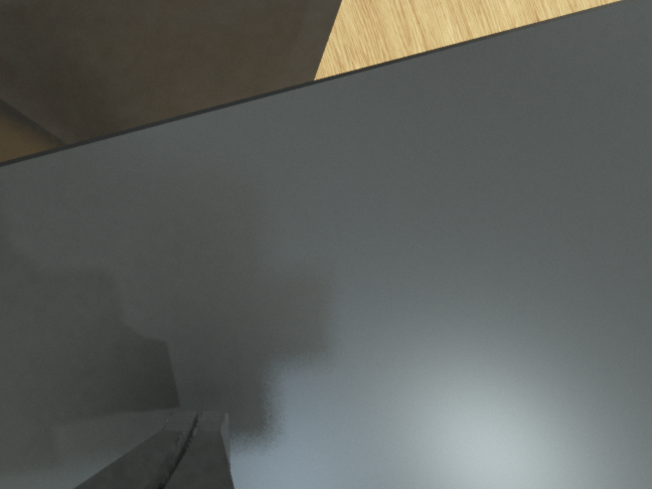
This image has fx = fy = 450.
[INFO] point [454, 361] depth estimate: 14.2 cm
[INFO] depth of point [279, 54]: 72.5 cm
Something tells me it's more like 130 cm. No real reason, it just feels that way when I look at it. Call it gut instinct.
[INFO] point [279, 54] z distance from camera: 72.5 cm
